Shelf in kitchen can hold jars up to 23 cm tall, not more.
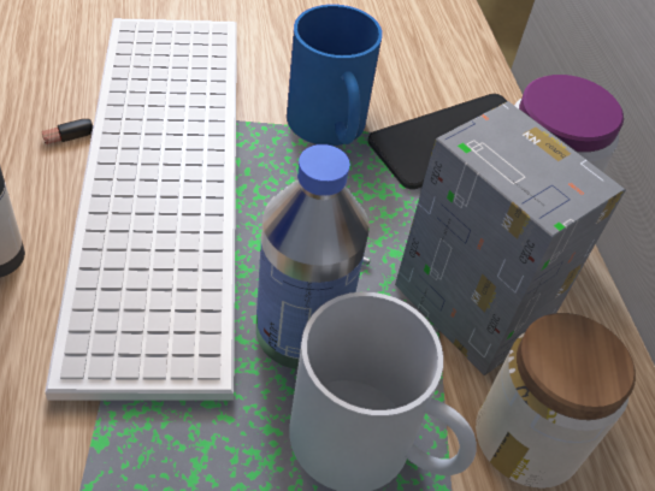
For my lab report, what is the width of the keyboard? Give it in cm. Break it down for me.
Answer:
Distance ≈ 66.2 cm
Opposite edges: (78, 208), (234, 212)
Size in pixels = √((234 − 78)² + (212 − 208)²) = 156 px
Focal length ≈ 800 px
Real size = distance × size in pixels / focal length = 66.2 × 156 / 800 = 12.9 cm
